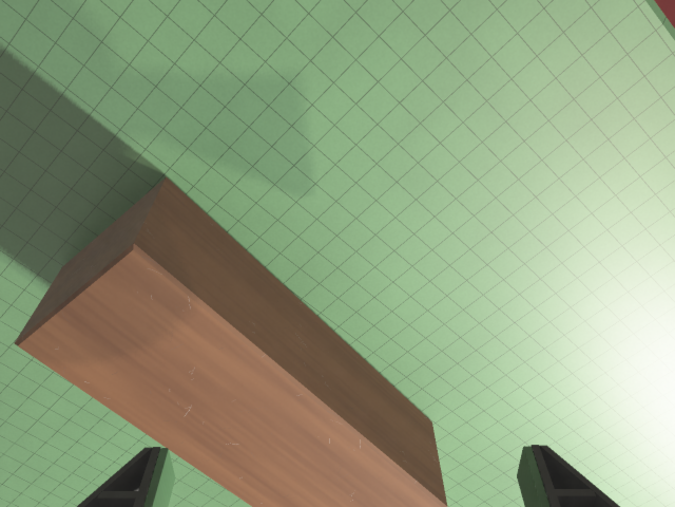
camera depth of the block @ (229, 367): 6.8 inches.
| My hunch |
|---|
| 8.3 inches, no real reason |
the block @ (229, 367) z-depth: 6.8 inches.
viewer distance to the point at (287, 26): 6.4 inches.
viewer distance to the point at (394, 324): 8.5 inches.
